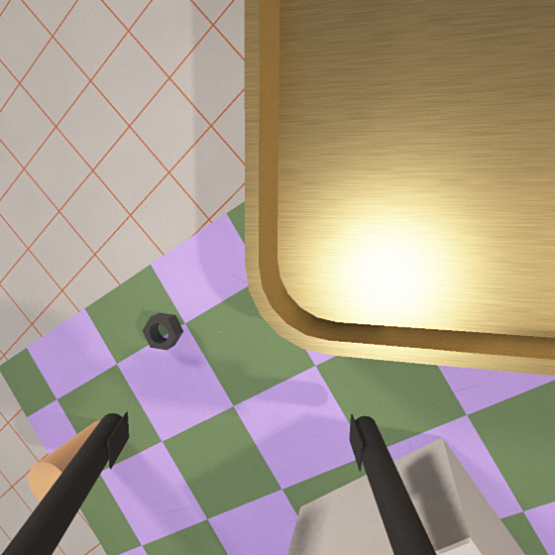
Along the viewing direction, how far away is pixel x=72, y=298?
218 mm
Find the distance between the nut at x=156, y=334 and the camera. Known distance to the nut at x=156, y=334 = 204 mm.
204 mm
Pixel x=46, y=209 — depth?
215 mm
